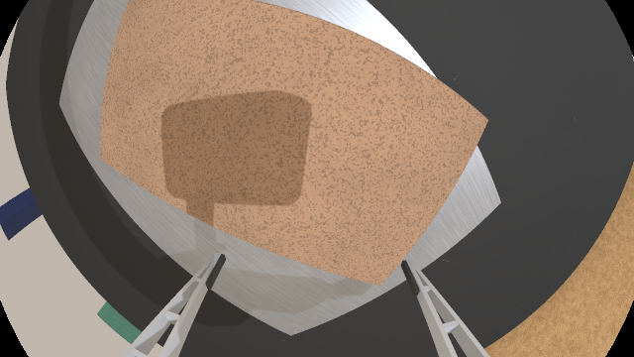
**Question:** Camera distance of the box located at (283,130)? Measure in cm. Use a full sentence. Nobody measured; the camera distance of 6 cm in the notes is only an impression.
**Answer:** The depth of the box located at (283,130) is 7.7 cm.

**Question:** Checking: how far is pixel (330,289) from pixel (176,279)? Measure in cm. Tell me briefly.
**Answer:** Straight-line distance, pixel (330,289) to pixel (176,279): 13.9 cm.

